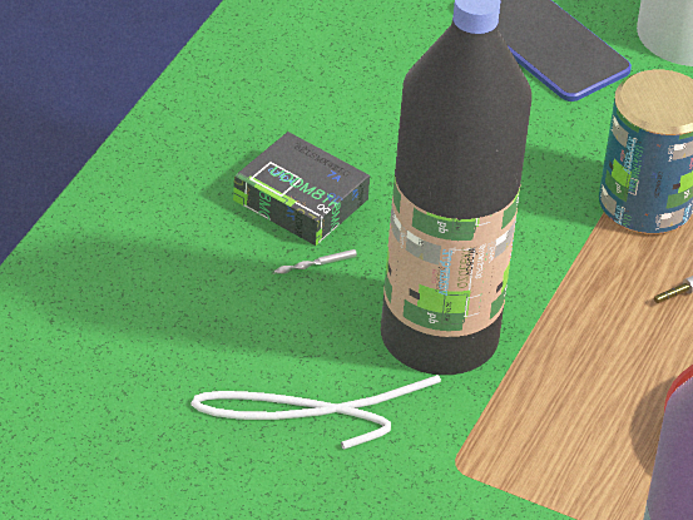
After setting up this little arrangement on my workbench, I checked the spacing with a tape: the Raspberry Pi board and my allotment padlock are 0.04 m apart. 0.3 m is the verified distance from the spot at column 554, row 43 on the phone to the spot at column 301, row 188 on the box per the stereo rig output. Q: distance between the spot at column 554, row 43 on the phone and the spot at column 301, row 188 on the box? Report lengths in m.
0.3
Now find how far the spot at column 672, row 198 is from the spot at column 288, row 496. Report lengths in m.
0.4
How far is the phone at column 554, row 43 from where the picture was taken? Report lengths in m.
2.22
